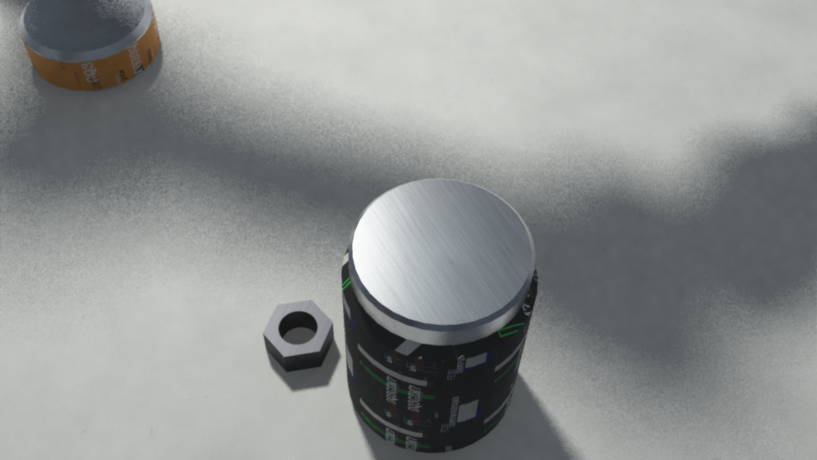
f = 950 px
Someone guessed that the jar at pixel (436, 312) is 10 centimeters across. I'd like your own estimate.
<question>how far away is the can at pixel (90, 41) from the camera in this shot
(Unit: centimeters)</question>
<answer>59.8 centimeters</answer>
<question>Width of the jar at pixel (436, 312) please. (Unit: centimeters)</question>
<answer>8.3 centimeters</answer>
